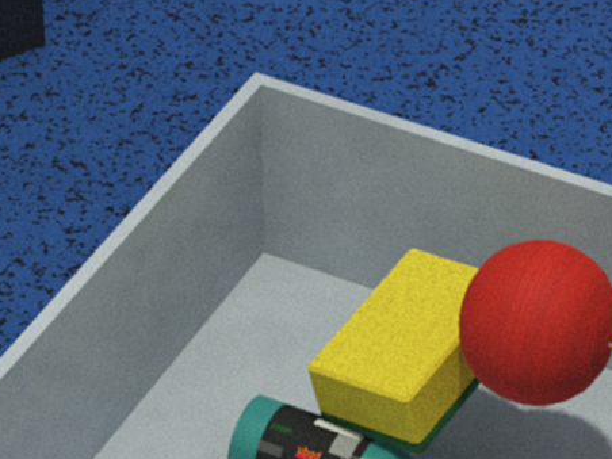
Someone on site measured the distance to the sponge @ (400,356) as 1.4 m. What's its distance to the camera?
1.4 m
